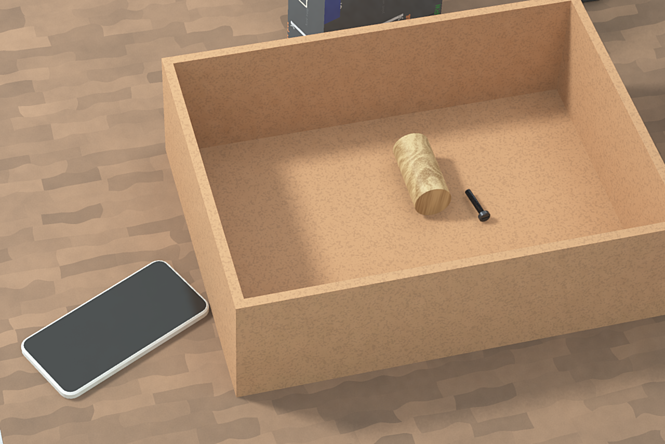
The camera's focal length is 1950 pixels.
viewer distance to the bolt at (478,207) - 6 ft.
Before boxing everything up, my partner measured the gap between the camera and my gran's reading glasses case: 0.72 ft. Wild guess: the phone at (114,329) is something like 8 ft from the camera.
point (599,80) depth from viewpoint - 6 ft.
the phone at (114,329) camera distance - 6 ft.
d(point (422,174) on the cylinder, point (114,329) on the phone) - 1 ft.
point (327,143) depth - 6 ft.
